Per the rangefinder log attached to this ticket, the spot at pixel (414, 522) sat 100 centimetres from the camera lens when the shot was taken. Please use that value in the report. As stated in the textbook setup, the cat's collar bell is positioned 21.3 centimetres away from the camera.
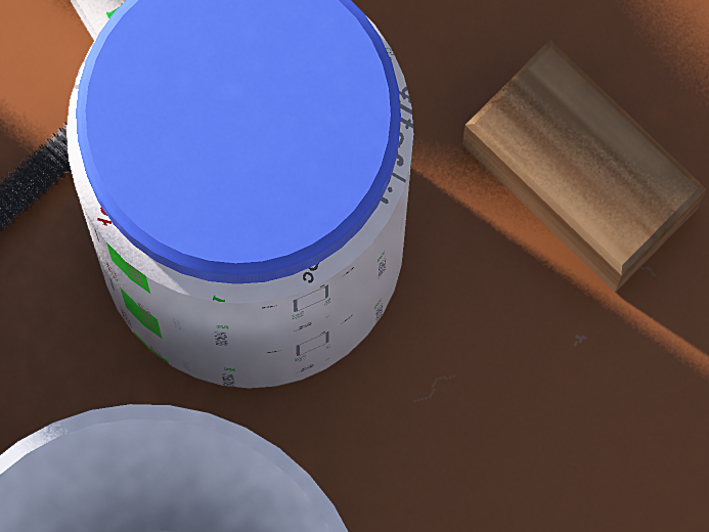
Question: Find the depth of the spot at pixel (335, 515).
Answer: About 91.1 centimetres.

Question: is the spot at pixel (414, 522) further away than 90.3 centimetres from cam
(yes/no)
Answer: Yes.

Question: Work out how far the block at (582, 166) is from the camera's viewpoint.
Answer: About 98.5 centimetres.

